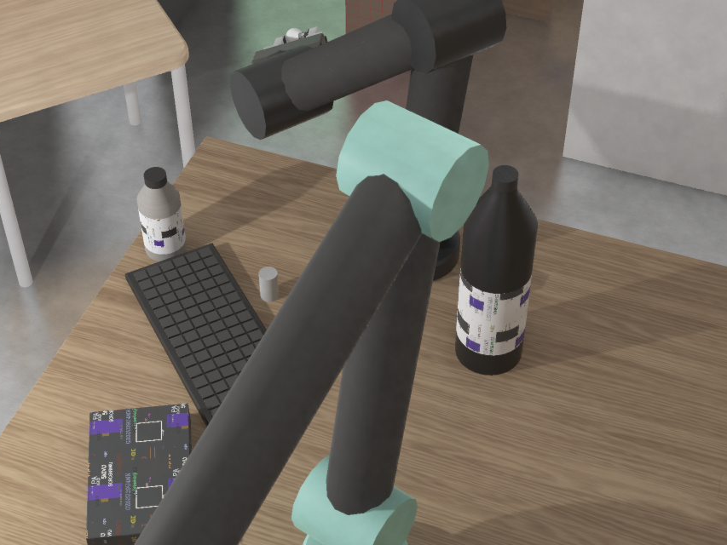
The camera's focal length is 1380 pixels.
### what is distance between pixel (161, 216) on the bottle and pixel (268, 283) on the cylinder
~0.17 metres

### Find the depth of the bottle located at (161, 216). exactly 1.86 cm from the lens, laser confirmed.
That 1.86 cm doesn't fit this picture. I'd estimate 1.86 metres.

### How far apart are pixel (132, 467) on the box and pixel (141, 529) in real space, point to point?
~0.09 metres

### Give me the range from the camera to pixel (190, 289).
~1.86 metres

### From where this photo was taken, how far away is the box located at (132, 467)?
~1.64 metres

